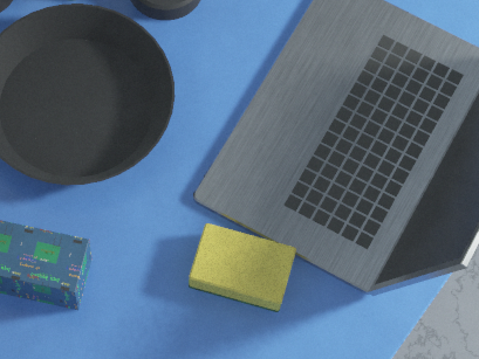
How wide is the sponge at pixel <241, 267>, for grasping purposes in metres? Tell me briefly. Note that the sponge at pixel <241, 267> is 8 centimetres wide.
0.08 m
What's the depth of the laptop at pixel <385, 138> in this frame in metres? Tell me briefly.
That's 1.69 m.
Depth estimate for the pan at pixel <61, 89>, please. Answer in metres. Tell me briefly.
That's 1.72 m.
